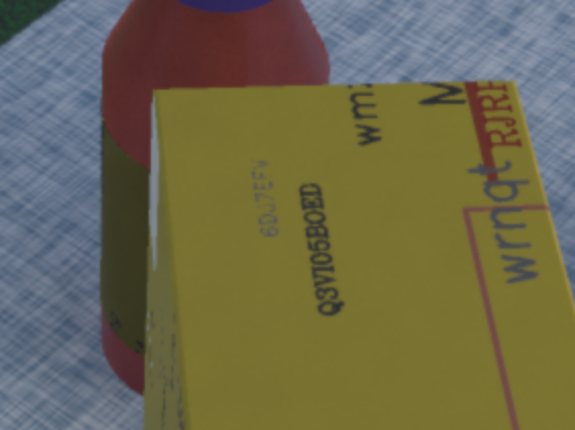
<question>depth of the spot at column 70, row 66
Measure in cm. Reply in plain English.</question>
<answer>I'd estimate 59.9cm.</answer>
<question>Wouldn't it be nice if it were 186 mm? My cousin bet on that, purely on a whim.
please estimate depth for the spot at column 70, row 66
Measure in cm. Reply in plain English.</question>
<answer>Roughly 59.9cm.</answer>
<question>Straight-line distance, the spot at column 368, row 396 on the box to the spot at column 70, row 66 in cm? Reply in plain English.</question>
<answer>Roughly 29.8cm.</answer>
